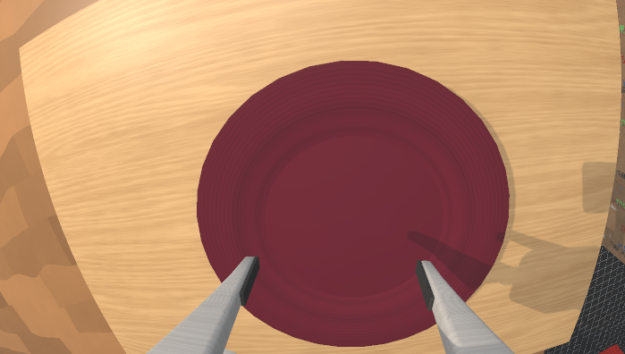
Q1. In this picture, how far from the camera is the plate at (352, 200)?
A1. around 22.5 cm

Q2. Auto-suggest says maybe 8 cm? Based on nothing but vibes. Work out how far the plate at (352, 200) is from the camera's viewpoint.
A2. around 22.5 cm

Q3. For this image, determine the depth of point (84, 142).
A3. around 23.4 cm

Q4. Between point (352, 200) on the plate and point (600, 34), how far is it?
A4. around 24.2 cm

